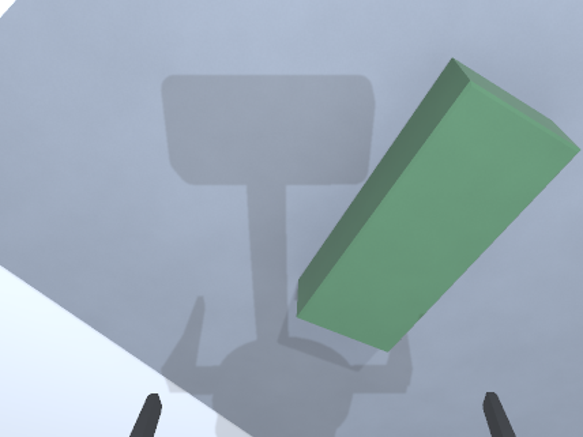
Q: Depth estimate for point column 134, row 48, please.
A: Around 7.4 inches.
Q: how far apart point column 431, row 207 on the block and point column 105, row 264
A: It's about 6.4 inches.
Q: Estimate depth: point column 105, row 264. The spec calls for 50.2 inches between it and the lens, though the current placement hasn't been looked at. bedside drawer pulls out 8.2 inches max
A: I'd say 9.7 inches.
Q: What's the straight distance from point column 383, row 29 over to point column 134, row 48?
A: The distance is about 3.7 inches.
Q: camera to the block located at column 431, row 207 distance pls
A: It's about 7.2 inches away.
